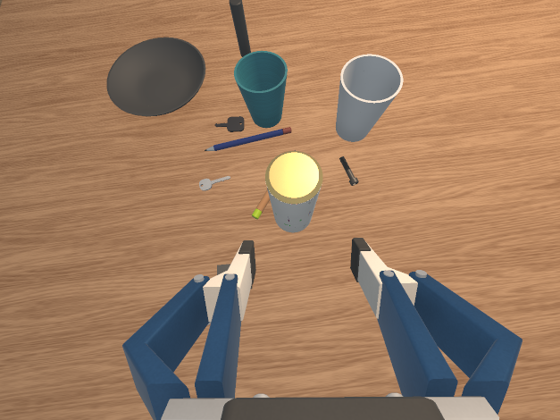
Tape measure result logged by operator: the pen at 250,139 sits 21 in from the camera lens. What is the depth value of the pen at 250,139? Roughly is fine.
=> 21 in
